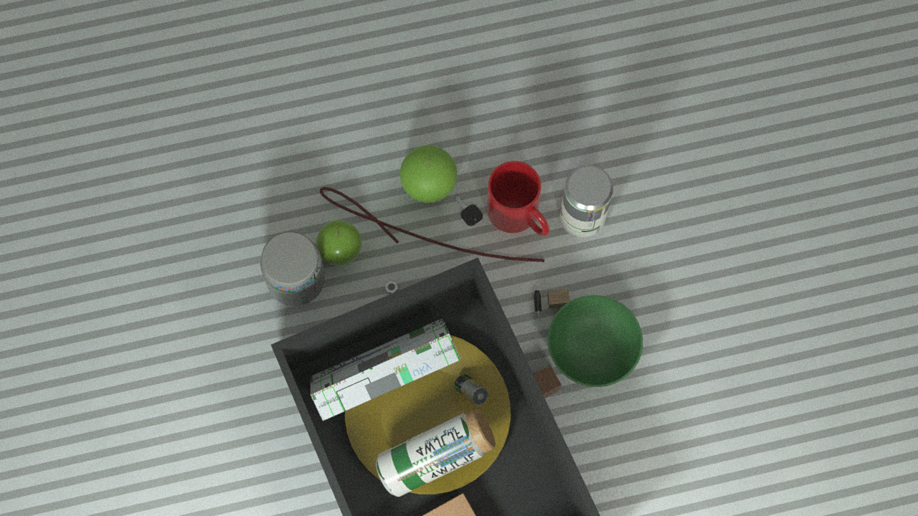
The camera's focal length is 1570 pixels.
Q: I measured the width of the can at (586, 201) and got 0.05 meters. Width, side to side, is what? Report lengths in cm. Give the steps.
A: Physical size ≈ 5.0 cm (from the question)
There's nothing to calculate: the width is 5.0 cm.
